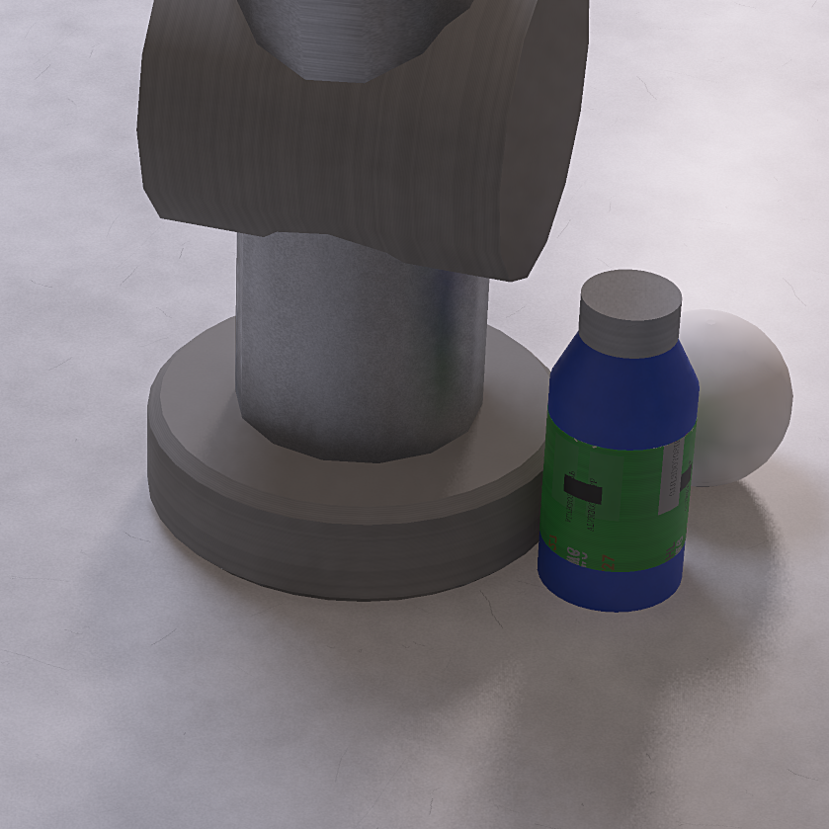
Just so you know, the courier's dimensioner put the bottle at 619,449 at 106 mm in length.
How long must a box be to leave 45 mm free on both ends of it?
196 mm
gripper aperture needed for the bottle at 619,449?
44 mm
